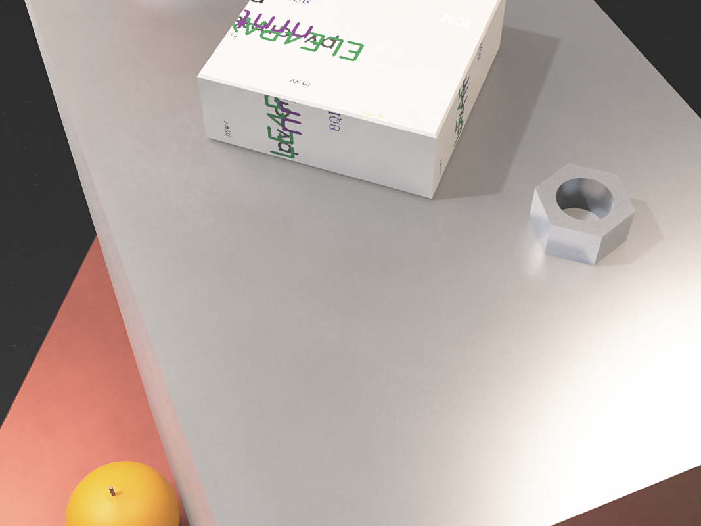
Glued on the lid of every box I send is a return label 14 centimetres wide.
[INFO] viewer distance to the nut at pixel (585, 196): 31.9 centimetres
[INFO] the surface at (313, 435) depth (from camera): 27.5 centimetres
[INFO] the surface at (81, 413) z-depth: 76.8 centimetres
